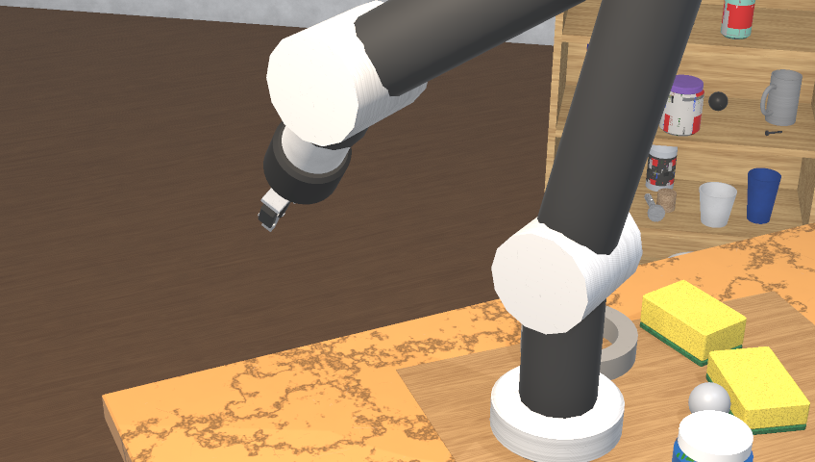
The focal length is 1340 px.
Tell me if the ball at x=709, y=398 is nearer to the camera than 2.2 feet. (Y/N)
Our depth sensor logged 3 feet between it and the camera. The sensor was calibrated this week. N
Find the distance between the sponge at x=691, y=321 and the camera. 3.3 feet
